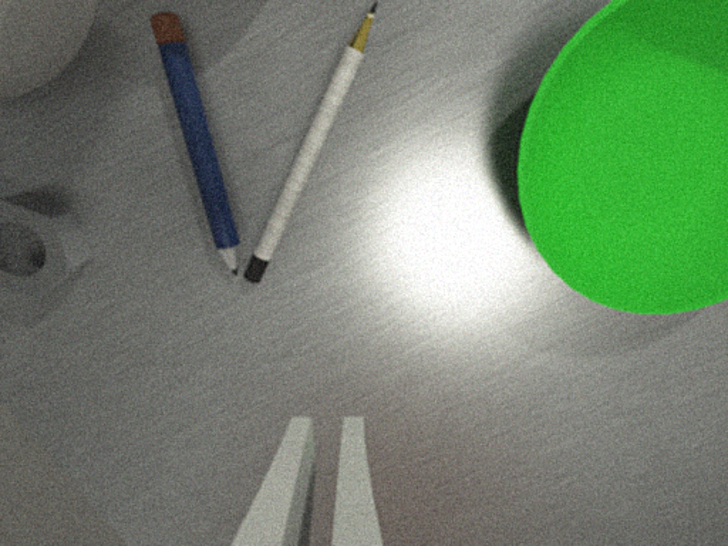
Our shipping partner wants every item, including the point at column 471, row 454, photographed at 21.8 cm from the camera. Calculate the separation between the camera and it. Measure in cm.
26.6

